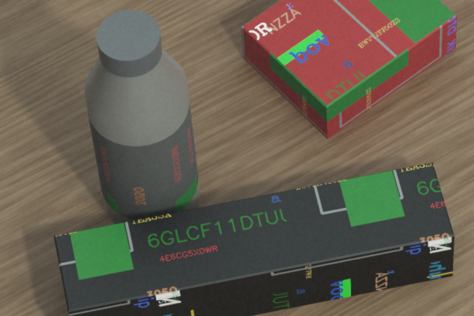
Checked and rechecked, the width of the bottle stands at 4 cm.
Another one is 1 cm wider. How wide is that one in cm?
5 cm
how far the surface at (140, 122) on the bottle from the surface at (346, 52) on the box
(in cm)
12 cm
